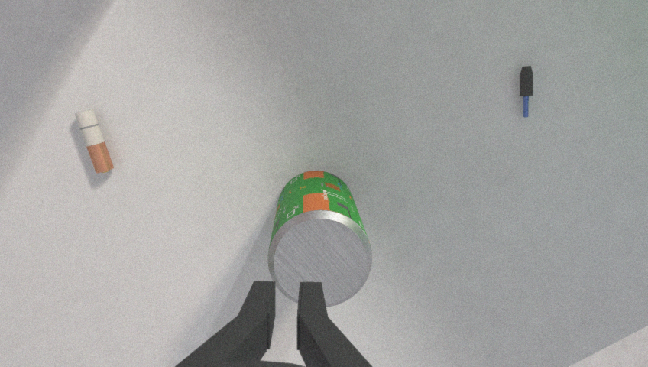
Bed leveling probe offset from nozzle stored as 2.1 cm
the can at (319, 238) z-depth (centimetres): 29
